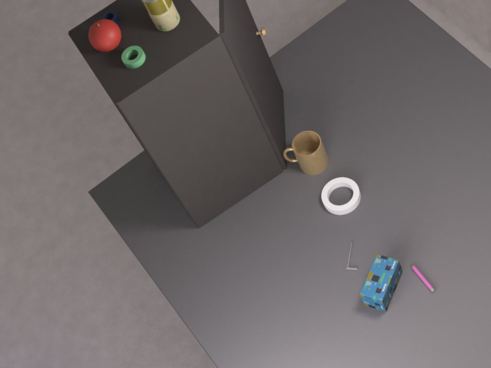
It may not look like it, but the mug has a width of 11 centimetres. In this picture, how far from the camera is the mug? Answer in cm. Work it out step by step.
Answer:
Physical size ≈ 11.0 cm (from the question)
Edges: (293, 139), (326, 166)
Size in the image = √((326 - 293)² + (166 - 139)²) = 43 px
Focal length ≈ 1060 px
Distance = focal length · physical size / size in the image = 1060 · 11.0 / 43 = 271.2 cm
